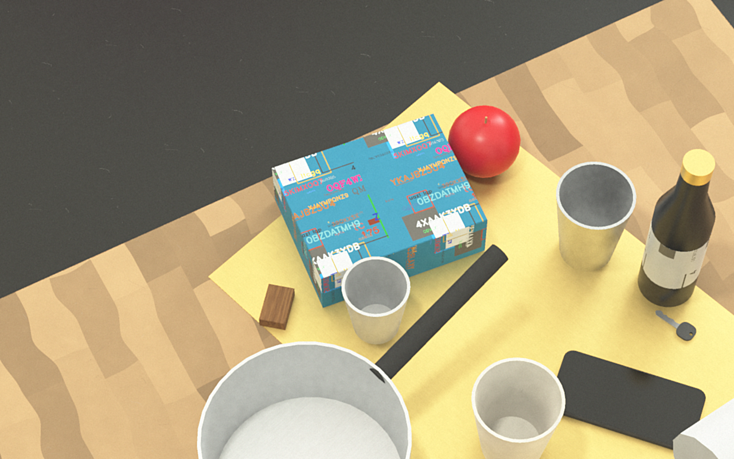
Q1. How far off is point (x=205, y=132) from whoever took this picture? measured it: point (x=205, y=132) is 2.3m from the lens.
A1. 2.3m

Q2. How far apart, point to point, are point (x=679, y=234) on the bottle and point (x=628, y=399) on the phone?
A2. roughly 0.15m

